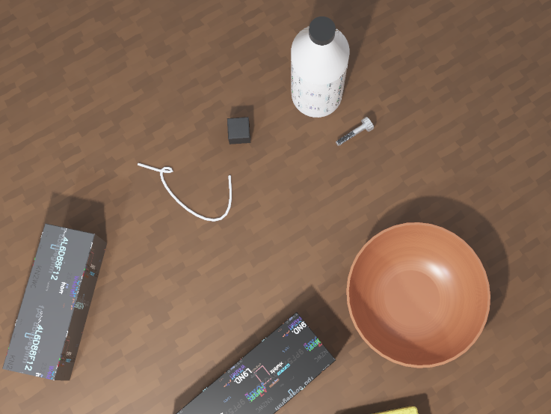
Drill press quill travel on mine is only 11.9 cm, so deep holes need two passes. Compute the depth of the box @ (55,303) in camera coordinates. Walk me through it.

Physical size ≈ 8.0 cm
Edges: (24, 294), (87, 312)
Size in pixels = √((87 - 24)² + (312 - 294)²) = 66 px
Focal length ≈ 840 px
Depth = focal length · physical size / size in pixels = 840 · 8.0 / 66 = 101.8 cm
